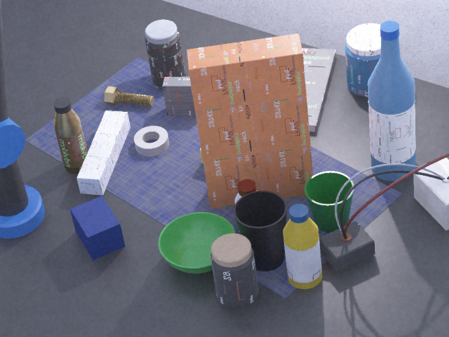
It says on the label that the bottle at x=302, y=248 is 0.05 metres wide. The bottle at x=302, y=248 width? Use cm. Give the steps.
Physical span ≈ 5.0 cm (given)
So the width is 5.0 cm.
